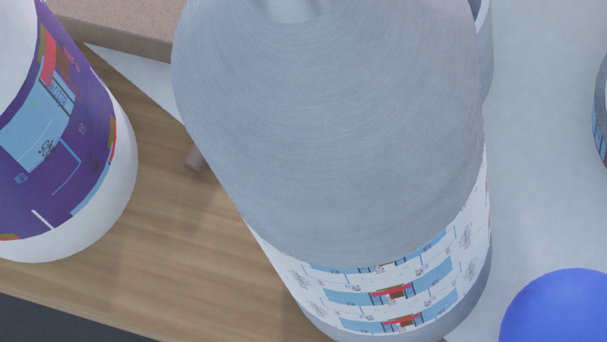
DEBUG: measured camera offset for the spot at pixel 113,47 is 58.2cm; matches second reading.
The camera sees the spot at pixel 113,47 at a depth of 58.2cm.
